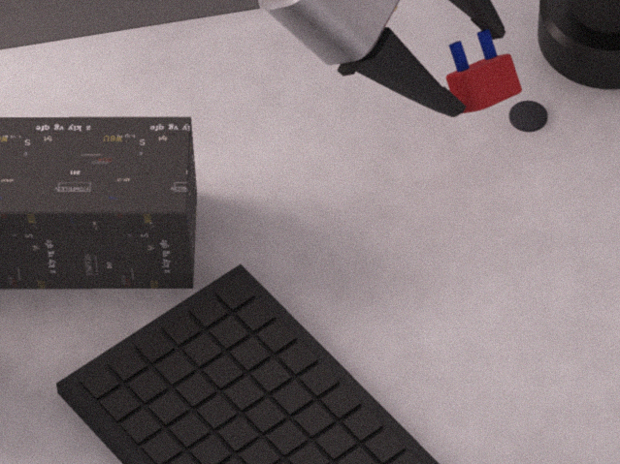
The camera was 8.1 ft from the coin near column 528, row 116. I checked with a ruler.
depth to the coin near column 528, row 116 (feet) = 8.1
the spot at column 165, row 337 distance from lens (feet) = 7.6
